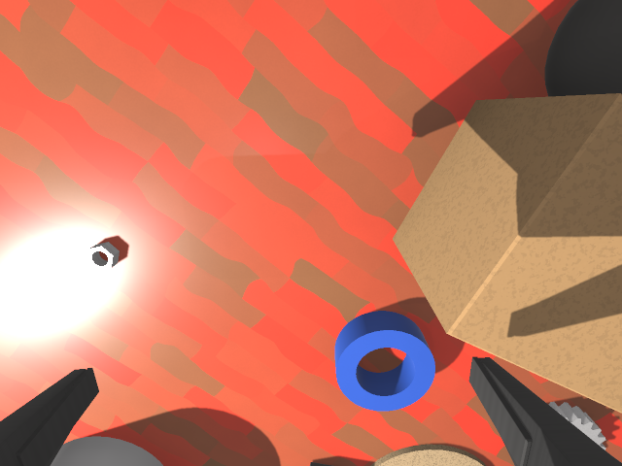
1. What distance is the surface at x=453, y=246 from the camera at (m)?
It's roughly 0.13 m from the lens.
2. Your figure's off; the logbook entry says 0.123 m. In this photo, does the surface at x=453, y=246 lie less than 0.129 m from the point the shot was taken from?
yes
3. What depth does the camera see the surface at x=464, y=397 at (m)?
It's 0.213 m away.
